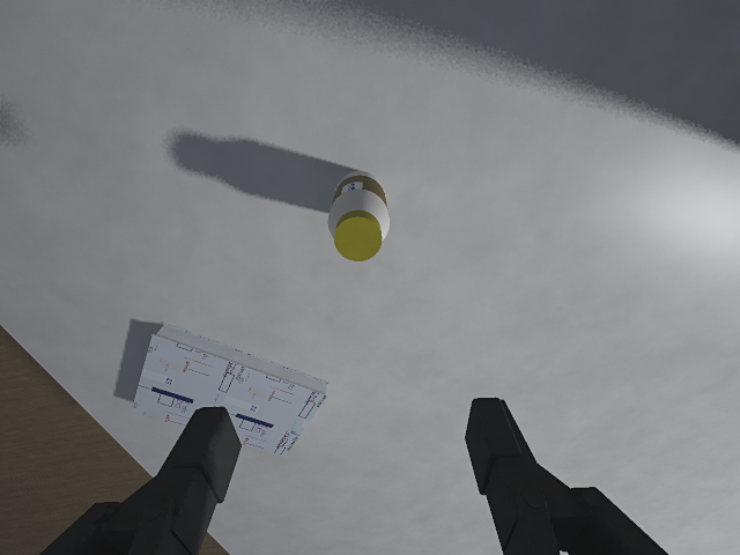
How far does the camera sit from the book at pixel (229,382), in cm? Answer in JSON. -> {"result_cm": 36.9}
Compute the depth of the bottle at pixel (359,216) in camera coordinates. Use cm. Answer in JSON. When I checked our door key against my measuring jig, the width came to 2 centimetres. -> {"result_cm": 19.9}
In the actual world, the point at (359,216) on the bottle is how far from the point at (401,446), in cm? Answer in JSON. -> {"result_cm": 38.6}
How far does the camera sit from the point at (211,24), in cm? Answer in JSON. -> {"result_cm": 22.7}
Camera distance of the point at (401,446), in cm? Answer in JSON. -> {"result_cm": 46.6}
